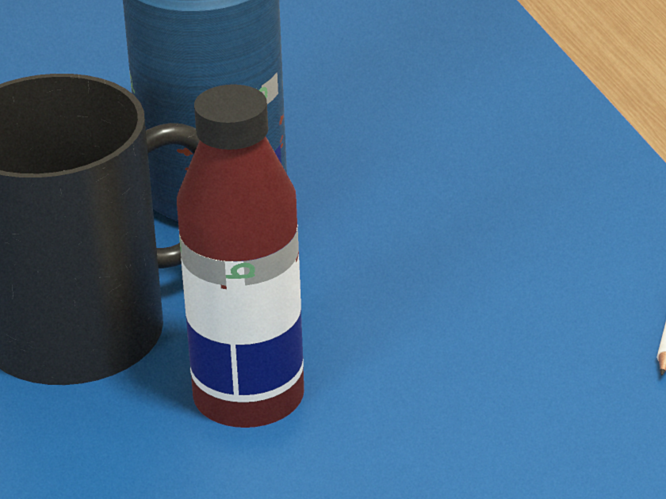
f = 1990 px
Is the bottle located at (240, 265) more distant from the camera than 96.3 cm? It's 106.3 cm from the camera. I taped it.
Yes.
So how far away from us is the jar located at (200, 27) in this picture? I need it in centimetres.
119.6 cm.
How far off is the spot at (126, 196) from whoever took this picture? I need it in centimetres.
111.5 cm.
